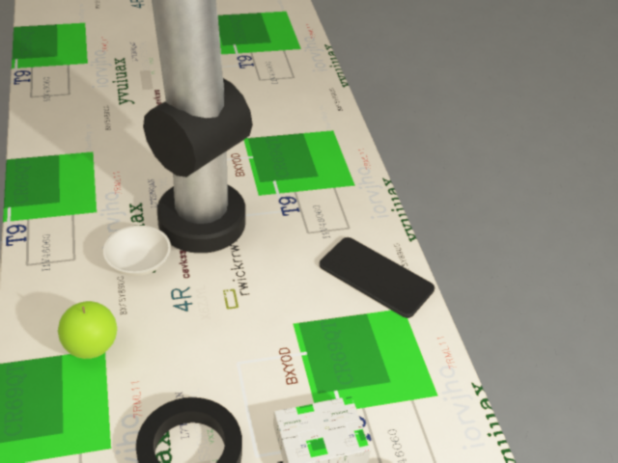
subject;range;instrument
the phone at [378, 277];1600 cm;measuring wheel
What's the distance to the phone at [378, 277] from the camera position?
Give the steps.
1600 cm can't be right, so I'll go by the picture.
Physical span ≈ 14.7 cm
Opposite edges: (330, 250), (423, 303)
Apparent span = √((423 - 330)² + (303 - 250)²) = 107 px
Focal length ≈ 810 px
Depth = focal length × physical span / apparent span = 810 × 14.7 / 107 = 111.3 cm
